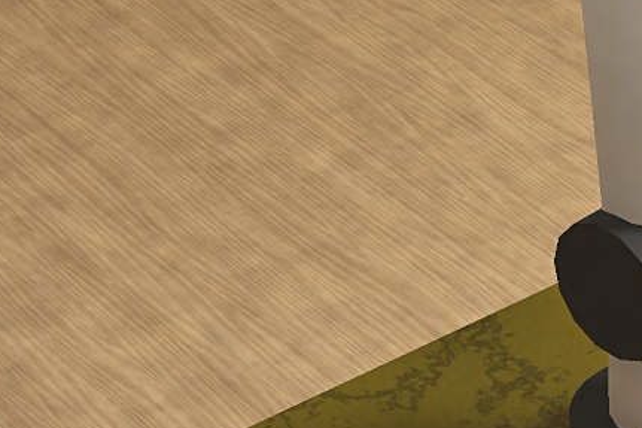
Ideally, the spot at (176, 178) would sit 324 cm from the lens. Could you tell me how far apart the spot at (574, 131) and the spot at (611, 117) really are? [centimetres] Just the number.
191
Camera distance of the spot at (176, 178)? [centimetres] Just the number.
413
